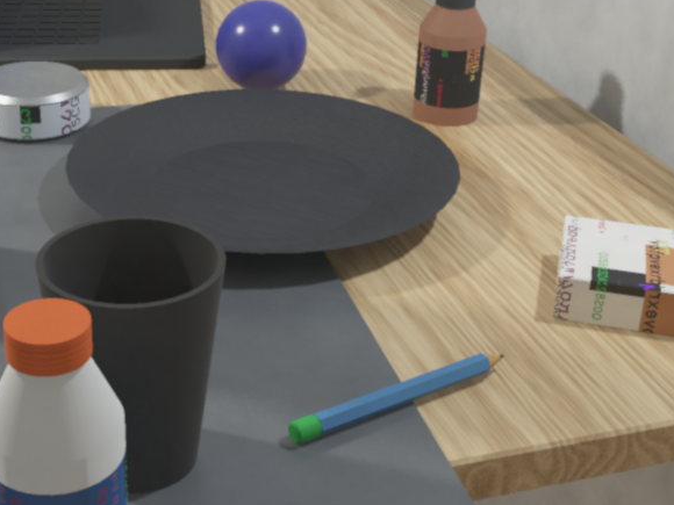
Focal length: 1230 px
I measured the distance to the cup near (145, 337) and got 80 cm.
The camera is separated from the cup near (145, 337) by 80 cm.
